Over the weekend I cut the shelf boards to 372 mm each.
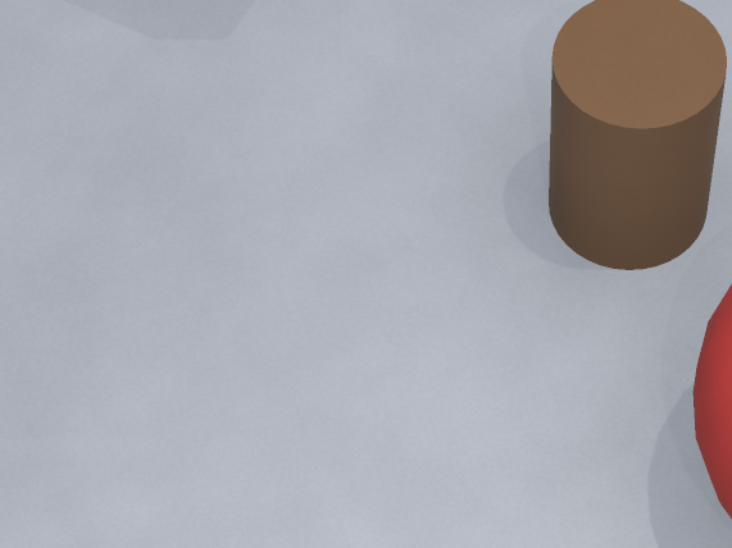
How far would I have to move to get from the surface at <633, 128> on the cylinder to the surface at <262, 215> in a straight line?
98 mm
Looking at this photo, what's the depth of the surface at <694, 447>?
443 mm
